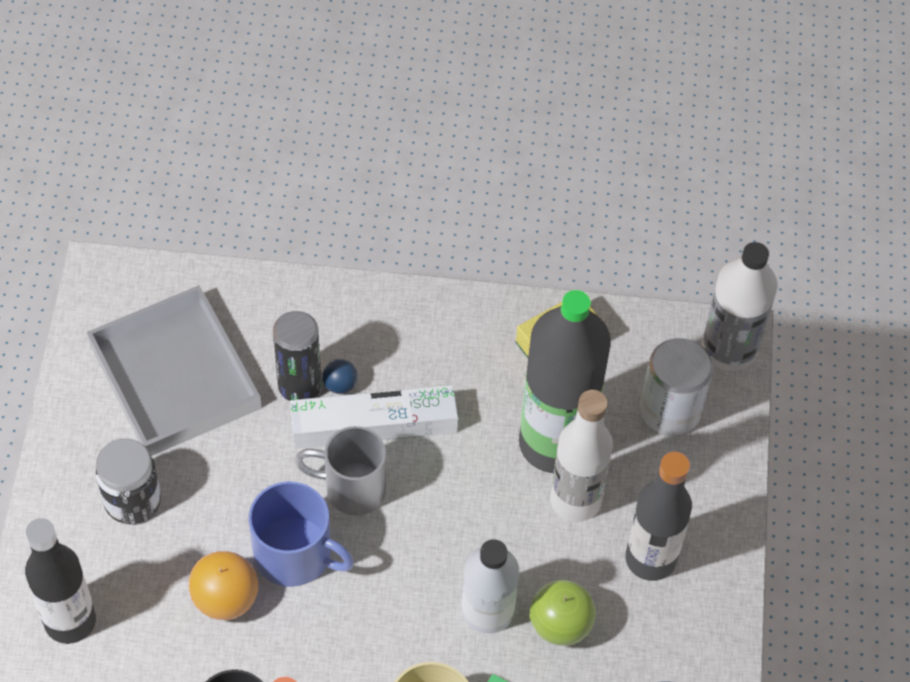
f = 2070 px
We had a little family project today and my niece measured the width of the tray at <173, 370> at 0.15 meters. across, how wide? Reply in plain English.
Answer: The width across the tray at <173, 370> works out to 0.15 meters.
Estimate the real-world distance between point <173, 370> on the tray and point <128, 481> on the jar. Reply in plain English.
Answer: A string stretched from point <173, 370> on the tray to point <128, 481> on the jar would measure 0.22 meters.
